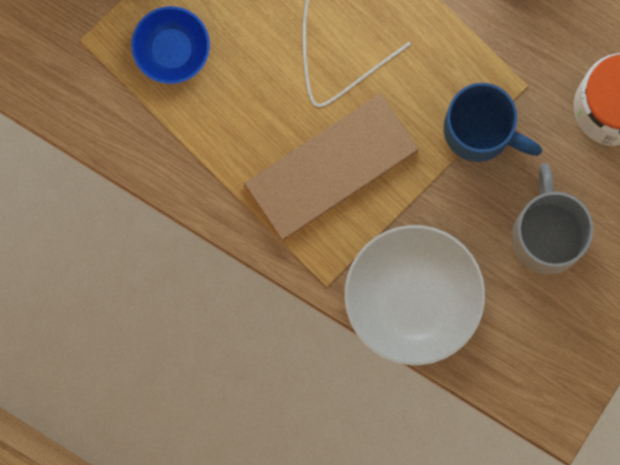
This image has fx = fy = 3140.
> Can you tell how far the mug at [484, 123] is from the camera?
approx. 3.43 metres
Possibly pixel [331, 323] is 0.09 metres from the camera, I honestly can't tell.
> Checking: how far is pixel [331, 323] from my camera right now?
approx. 4.3 metres
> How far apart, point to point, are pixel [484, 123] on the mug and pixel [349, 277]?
approx. 0.23 metres
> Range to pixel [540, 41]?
approx. 3.45 metres
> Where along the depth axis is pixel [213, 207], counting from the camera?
approx. 3.43 metres
